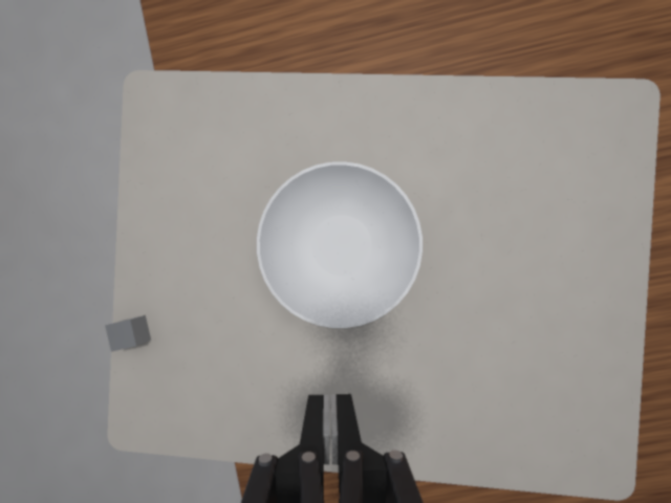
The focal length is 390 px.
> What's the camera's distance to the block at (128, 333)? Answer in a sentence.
I'd estimate 43 cm.
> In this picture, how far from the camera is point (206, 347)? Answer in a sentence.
That's 45.4 cm.
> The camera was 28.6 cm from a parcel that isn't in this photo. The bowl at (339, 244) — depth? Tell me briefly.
Close to 43.6 cm.
